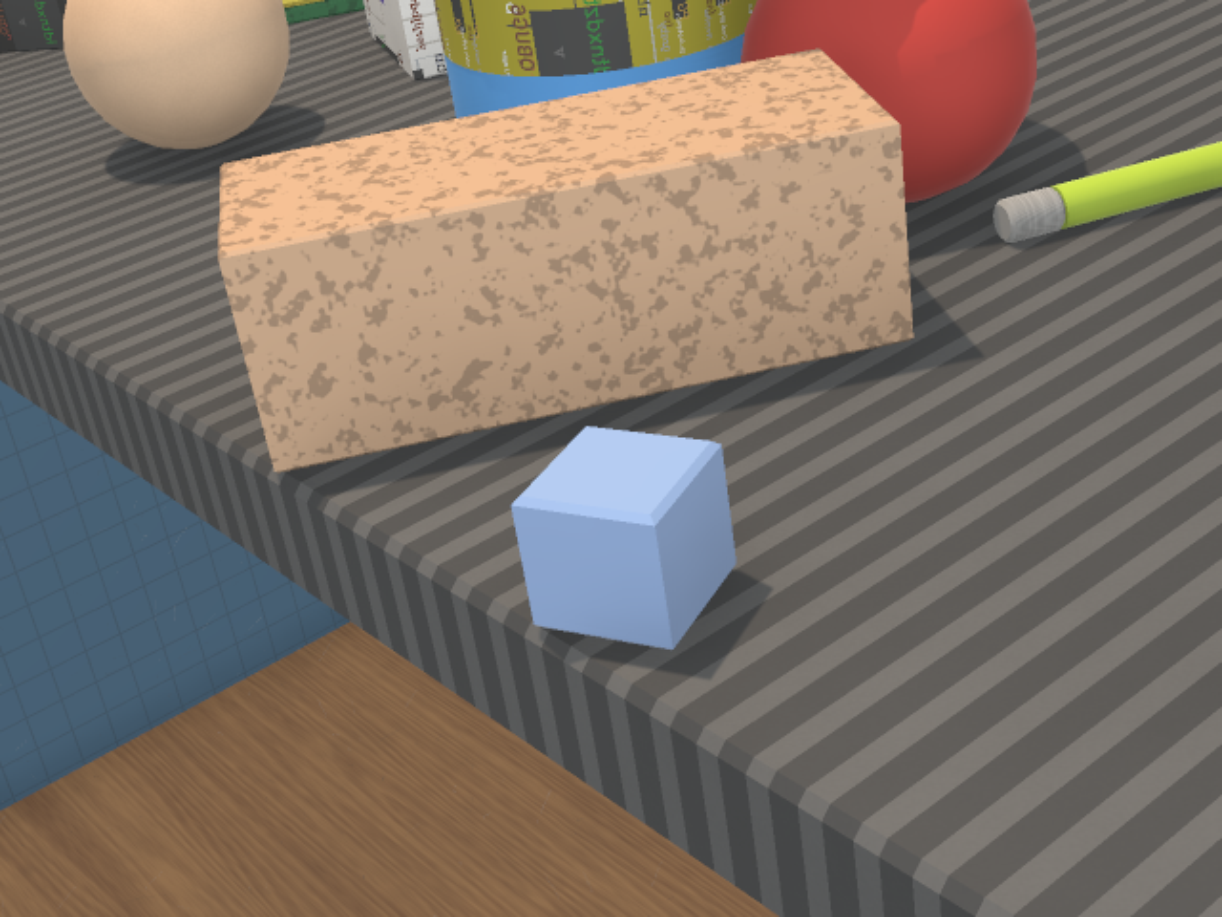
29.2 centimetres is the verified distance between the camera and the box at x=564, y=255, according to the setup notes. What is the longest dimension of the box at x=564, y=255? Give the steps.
Depth ≈ 29.2 cm (from the question)
Endpoints: (235, 321), (902, 182)
Span in pixels = √((902 - 235)² + (321 - 182)²) = 681 px
Focal length ≈ 1810 px
Real span = depth × span in pixels / focal length = 29.2 × 681 / 1810 = 11.0 cm
